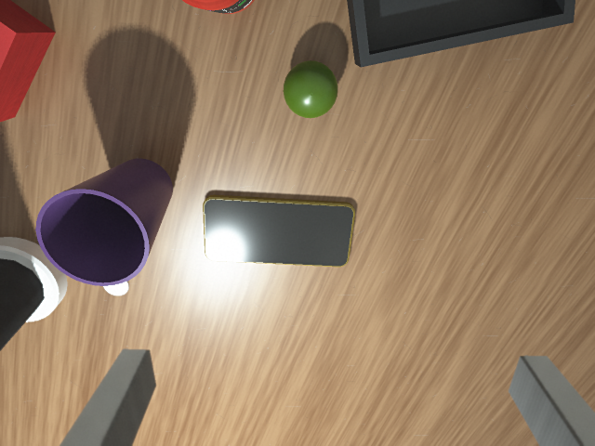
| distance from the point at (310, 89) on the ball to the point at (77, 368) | 0.412m. |
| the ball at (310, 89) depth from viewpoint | 0.297m. |
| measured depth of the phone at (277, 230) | 0.385m. |
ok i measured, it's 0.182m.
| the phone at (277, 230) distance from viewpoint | 0.182m. |
